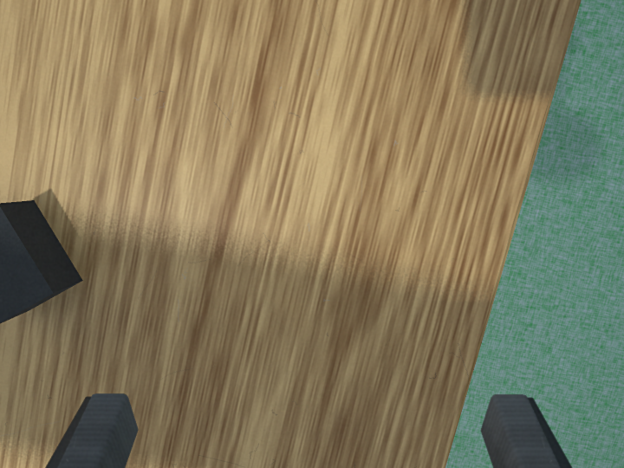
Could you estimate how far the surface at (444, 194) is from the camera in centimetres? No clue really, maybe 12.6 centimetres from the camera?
17.3
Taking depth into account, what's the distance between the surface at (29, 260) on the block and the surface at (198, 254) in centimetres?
5.7
